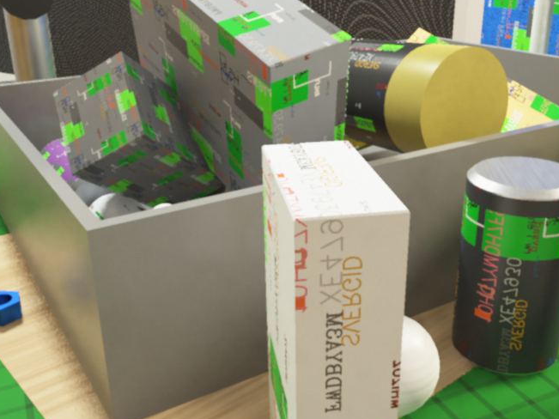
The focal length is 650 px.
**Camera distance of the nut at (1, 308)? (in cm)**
45.7 centimeters

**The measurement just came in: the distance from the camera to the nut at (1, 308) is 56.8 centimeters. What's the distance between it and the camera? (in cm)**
56.8 centimeters

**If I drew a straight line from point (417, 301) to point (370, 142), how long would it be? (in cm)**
18.2 centimeters

